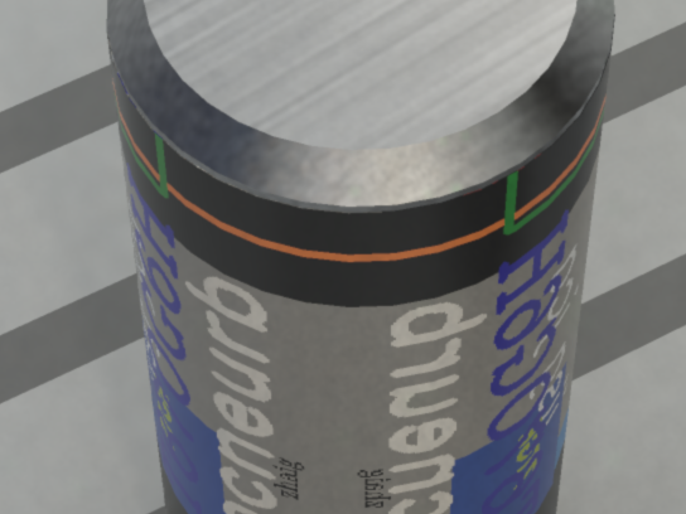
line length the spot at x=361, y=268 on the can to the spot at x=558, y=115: 25 mm
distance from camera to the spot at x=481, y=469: 322 mm
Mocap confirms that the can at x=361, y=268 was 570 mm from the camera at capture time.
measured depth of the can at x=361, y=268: 570 mm
